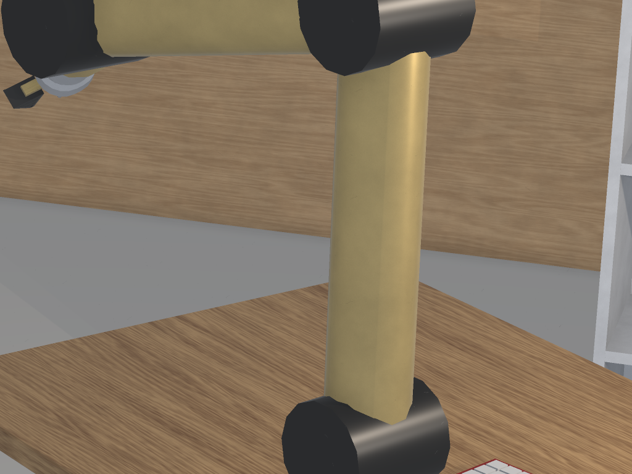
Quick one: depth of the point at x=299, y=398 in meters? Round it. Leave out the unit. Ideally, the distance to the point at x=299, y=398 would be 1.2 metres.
3
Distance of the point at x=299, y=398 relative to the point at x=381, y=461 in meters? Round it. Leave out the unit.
0.5
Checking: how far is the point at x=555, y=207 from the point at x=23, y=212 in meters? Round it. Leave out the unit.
1.1
